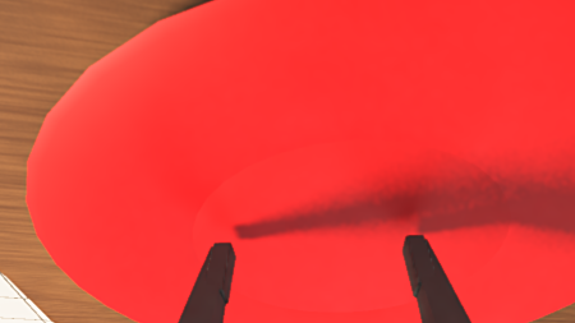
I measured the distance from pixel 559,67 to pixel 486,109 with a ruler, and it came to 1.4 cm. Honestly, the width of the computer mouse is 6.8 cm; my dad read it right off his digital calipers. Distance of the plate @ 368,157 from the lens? 8.5 cm
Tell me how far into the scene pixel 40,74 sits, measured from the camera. 7.6 cm
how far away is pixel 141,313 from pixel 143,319 0.6 cm
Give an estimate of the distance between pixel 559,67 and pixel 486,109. 1.4 cm
